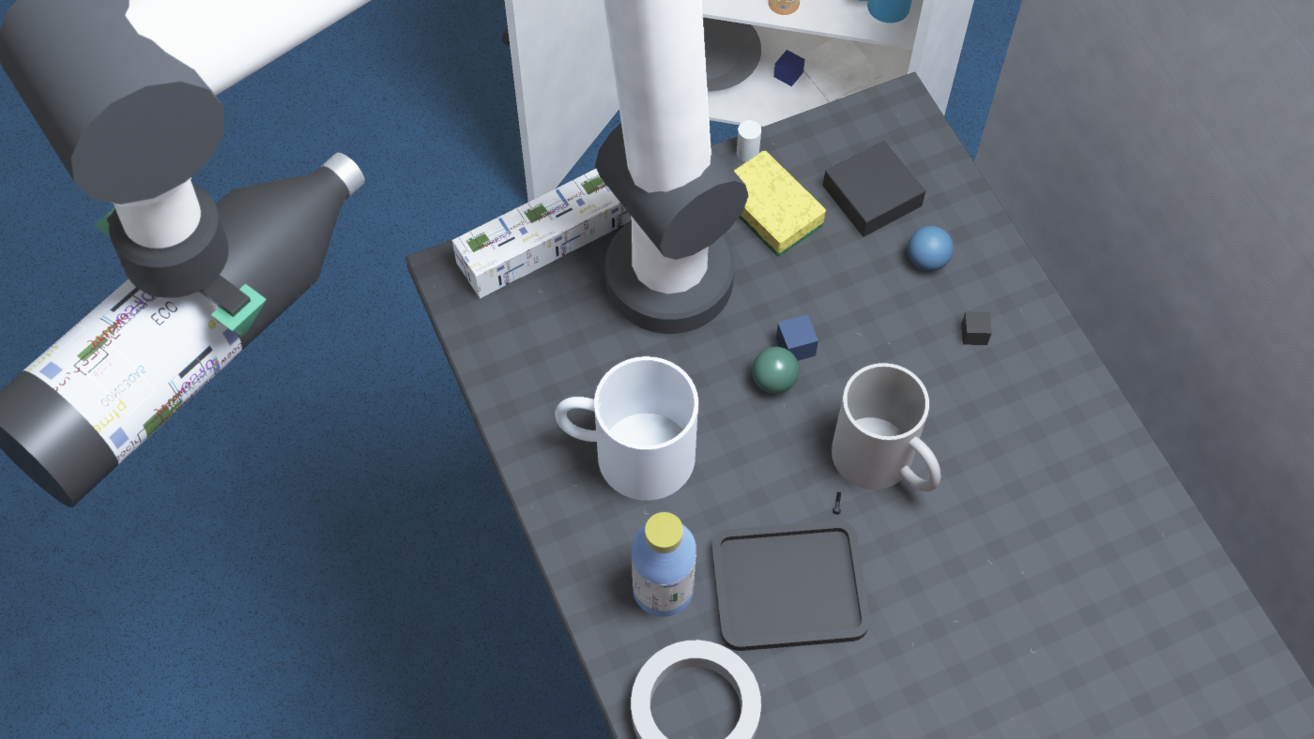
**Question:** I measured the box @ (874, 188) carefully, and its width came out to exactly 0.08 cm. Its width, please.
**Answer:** Roughly 0.08 m. The 0.08 cm figure must have the wrong number or unit.

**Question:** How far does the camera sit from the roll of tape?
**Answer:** 1.37 m

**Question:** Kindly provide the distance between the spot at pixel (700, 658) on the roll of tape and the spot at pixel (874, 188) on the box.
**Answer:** 0.5 m

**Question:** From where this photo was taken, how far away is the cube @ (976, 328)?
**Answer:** 1.52 m

